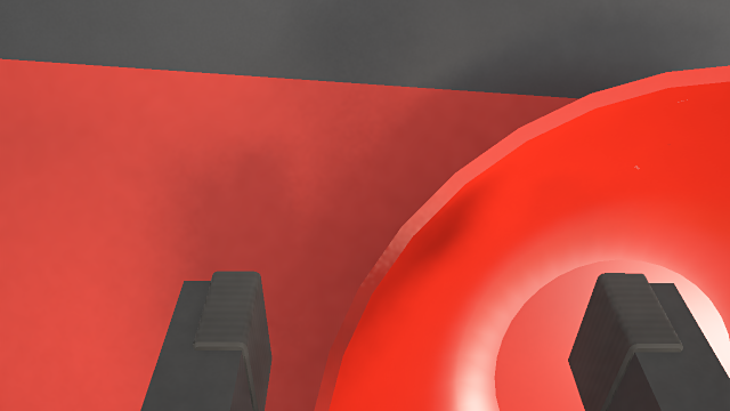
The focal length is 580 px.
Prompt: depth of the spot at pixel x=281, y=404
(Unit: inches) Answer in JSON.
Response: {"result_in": 7}

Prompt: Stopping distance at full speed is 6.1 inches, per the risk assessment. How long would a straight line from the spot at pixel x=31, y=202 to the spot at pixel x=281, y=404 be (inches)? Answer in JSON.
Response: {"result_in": 3.7}

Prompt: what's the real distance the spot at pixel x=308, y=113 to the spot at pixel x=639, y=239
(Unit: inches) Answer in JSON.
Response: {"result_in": 3.9}

